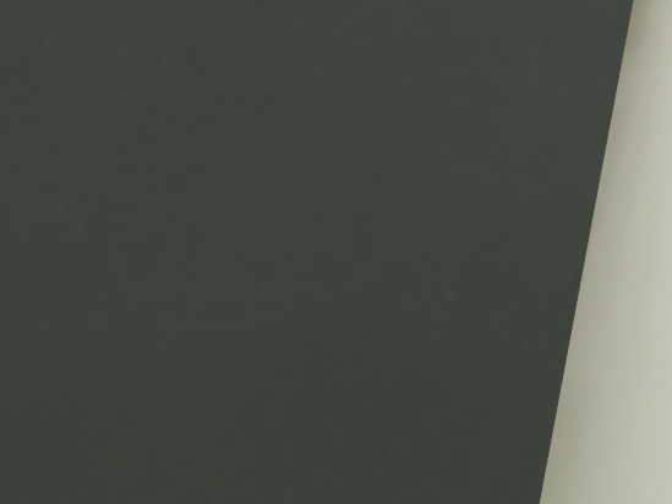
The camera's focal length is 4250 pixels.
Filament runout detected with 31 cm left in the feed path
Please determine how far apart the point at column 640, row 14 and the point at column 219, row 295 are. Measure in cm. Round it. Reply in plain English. My estimate is 13 cm.
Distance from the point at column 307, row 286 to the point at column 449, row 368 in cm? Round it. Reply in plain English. Just about 4 cm.
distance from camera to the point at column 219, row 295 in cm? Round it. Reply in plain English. Looks like 56 cm.
